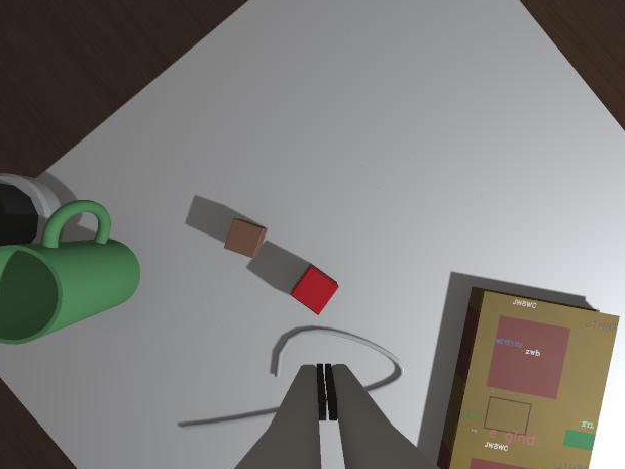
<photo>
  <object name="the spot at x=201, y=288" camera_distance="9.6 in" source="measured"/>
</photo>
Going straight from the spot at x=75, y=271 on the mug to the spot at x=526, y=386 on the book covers 11.2 in.
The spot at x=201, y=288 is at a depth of 9.6 in.
